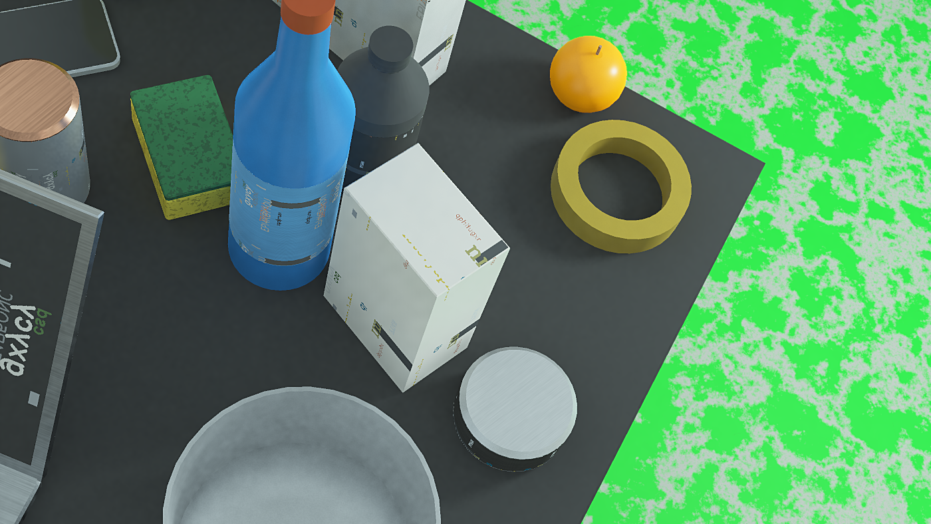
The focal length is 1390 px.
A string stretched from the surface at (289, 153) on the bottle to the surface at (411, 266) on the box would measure 10.3 centimeters.
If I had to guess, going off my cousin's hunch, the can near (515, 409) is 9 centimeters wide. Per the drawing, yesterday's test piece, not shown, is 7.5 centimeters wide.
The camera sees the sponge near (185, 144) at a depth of 102.4 centimeters.
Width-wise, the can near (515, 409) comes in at 8.3 centimeters.
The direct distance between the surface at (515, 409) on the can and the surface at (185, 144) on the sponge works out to 31.1 centimeters.
